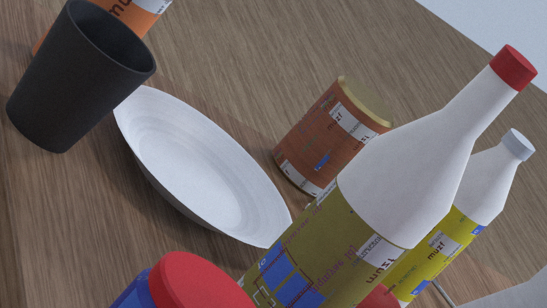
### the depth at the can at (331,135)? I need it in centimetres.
136.2 cm, roughly.

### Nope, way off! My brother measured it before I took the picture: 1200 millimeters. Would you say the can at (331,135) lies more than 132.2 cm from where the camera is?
no

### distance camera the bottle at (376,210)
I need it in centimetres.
Depth: 85.3 cm.

